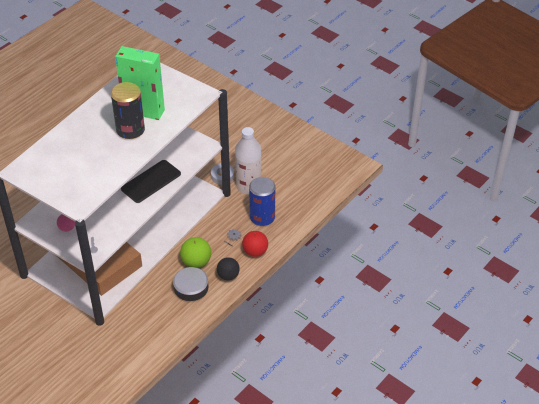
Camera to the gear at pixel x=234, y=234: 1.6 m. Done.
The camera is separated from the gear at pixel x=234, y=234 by 1.6 m.
